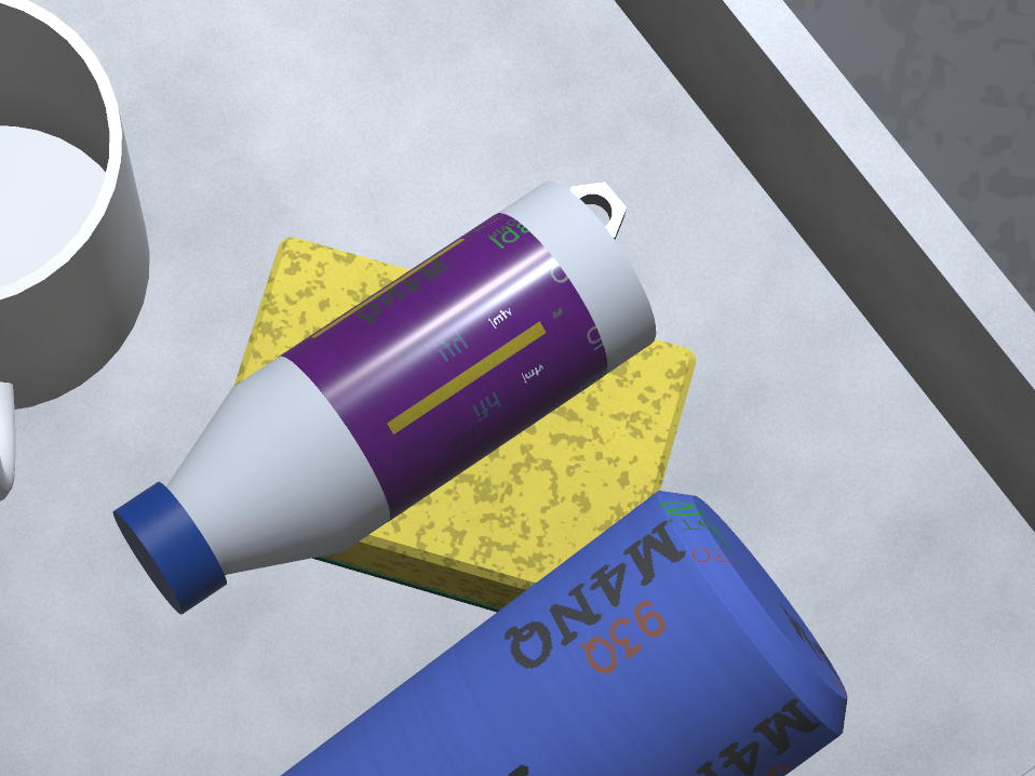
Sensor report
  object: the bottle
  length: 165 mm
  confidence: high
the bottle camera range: 871 mm
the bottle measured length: 165 mm
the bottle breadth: 57 mm
